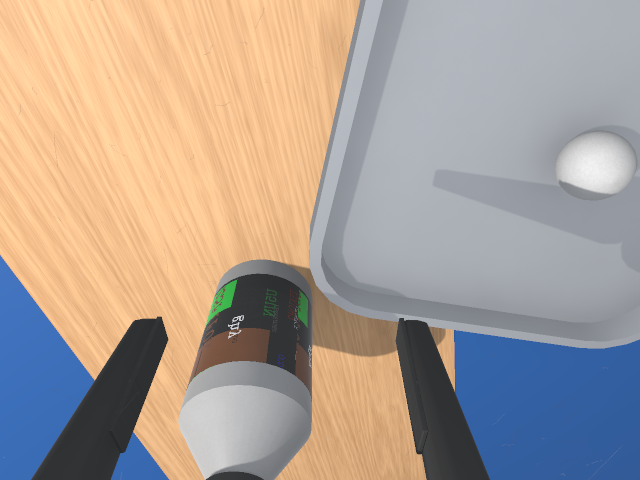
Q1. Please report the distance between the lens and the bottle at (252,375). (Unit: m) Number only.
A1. 0.196

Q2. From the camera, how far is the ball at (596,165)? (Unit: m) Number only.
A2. 0.2

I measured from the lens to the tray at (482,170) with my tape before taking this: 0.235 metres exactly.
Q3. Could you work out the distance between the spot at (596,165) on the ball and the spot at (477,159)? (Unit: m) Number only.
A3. 0.056

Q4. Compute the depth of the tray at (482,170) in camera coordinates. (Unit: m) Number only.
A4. 0.235

